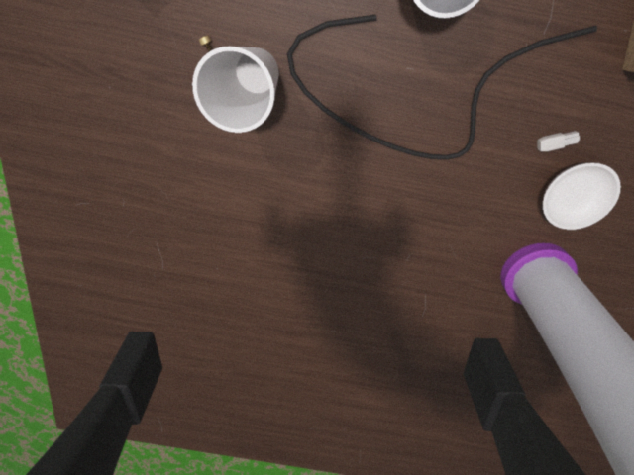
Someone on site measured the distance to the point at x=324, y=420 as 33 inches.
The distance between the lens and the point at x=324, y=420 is 33 inches.
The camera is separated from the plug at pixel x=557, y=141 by 20.4 inches.
